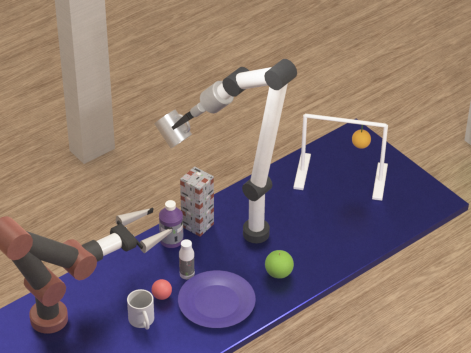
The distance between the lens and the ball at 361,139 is 13.6 ft.
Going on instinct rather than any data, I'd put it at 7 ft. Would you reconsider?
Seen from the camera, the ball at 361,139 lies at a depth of 13.6 ft.
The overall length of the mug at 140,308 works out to 0.3 ft.
